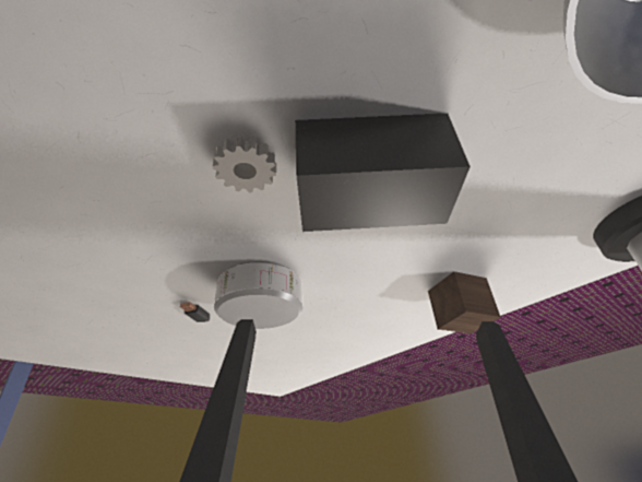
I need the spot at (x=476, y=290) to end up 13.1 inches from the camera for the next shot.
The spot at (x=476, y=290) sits 14.9 inches from the camera.
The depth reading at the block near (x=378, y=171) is 7.6 inches.
